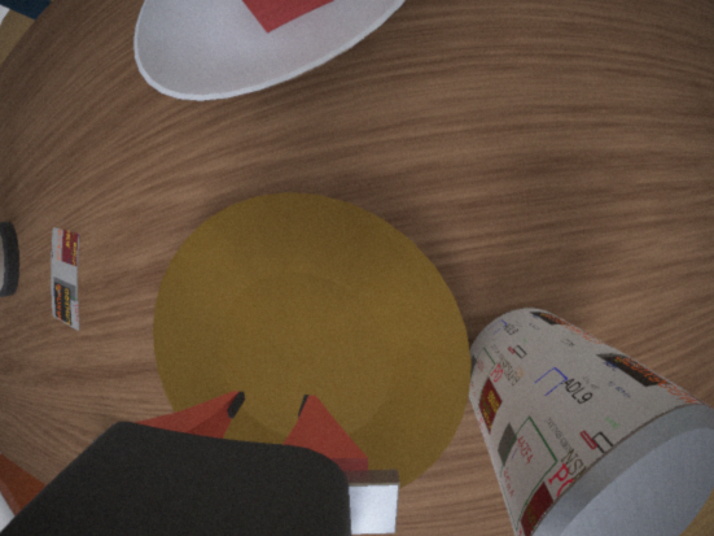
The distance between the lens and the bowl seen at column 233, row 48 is 166 millimetres.
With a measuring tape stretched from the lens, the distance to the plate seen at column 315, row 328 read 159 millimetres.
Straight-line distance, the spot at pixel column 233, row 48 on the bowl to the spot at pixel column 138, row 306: 173 millimetres.
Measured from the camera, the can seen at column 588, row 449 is 46 millimetres away.
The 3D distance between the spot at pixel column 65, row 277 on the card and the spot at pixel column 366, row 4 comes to 293 millimetres.
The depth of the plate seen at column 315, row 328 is 159 millimetres.
